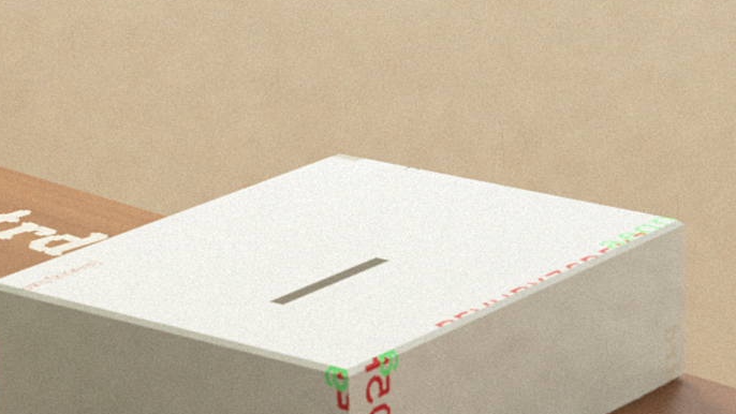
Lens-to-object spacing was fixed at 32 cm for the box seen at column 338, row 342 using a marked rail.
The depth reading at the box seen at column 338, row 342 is 32 cm.
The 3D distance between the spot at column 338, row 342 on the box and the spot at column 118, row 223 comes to 11.4 cm.
